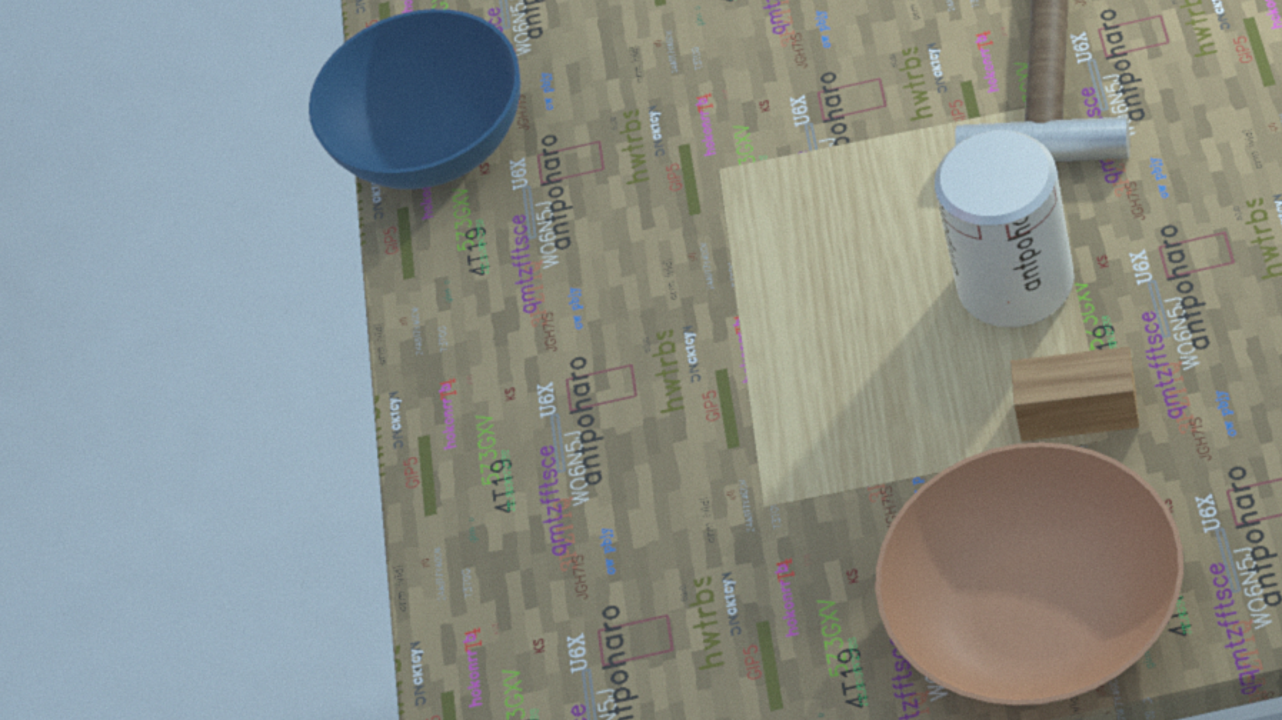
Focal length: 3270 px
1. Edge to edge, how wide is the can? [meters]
0.07
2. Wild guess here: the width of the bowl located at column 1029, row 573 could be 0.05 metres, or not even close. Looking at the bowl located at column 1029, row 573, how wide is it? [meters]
0.18
